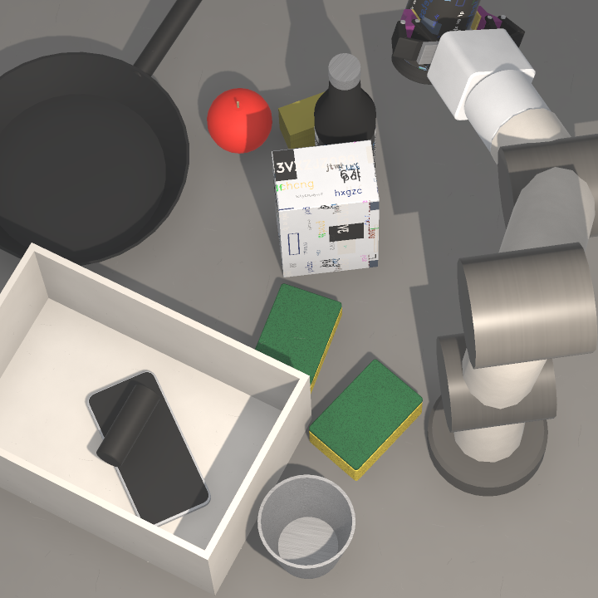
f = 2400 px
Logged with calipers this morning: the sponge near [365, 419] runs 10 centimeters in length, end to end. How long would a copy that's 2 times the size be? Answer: 20 centimeters
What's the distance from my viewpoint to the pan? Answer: 238 centimeters
